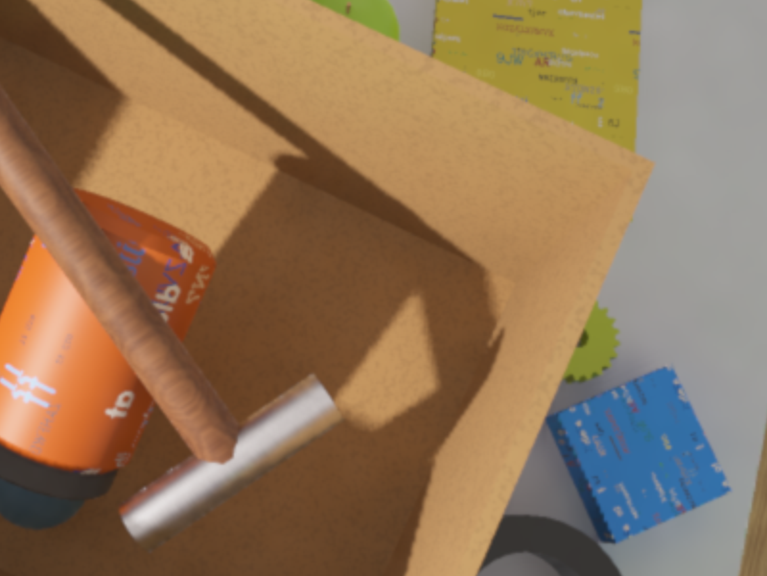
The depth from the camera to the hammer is 45 centimetres.
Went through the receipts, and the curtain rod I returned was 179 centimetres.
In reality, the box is 8 centimetres wide.
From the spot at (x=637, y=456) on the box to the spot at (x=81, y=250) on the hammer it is 34 centimetres.
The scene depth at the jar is 48 centimetres.
